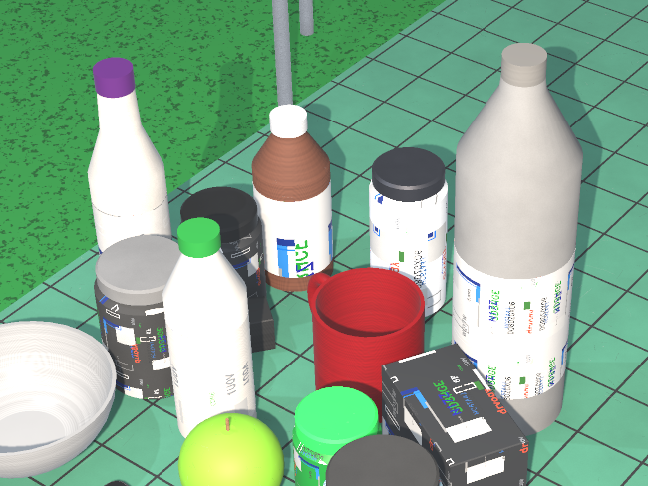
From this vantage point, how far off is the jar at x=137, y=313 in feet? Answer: 4.1ft
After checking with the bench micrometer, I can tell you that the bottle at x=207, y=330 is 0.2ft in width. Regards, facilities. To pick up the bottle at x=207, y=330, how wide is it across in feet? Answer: 0.2ft
